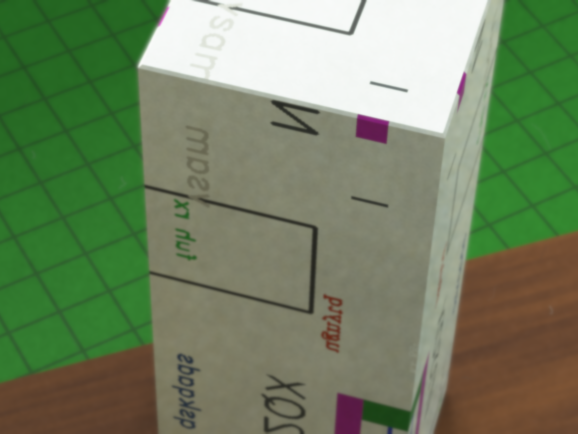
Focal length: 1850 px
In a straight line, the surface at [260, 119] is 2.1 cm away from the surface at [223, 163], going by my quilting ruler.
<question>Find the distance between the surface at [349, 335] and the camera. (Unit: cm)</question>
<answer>49.6</answer>
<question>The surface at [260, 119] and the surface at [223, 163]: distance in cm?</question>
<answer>2.1</answer>
